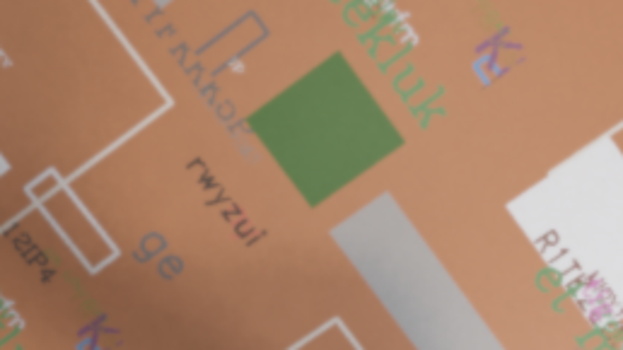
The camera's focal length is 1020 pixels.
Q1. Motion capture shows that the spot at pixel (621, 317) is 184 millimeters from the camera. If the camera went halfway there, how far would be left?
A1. 92 millimeters.

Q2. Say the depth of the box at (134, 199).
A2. Approximately 174 millimeters.

